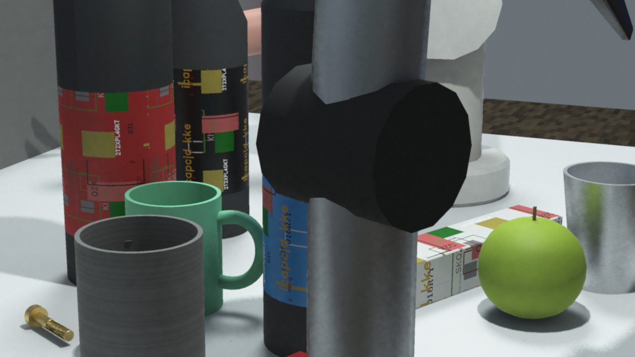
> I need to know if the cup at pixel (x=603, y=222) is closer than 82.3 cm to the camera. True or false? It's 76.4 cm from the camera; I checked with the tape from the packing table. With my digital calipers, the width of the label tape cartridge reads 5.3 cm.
True.
